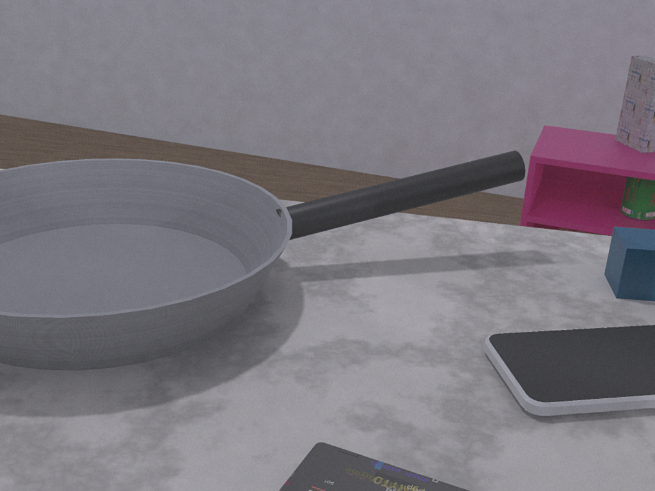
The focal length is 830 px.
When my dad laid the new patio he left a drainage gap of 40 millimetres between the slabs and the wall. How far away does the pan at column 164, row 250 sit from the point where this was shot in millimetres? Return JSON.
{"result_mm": 568}

